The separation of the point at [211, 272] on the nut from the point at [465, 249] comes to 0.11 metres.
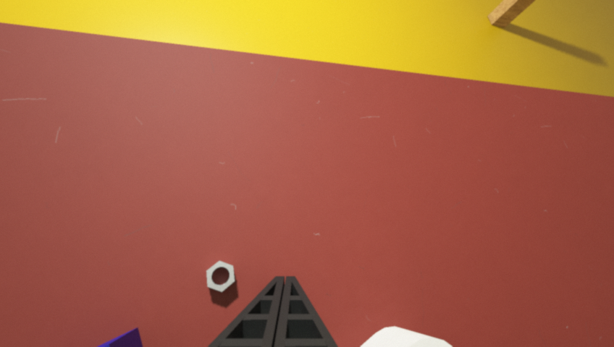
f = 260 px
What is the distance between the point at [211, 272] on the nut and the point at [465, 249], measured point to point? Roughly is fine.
0.11 metres.
